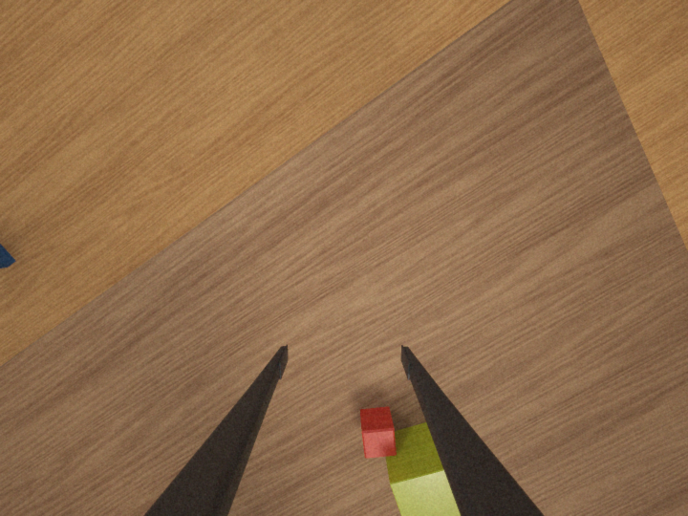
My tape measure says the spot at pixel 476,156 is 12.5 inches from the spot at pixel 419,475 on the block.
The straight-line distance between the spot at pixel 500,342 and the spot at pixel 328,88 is 47.5 inches.
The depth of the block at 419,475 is 10.3 inches.
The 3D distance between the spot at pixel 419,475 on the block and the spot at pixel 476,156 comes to 12.5 inches.
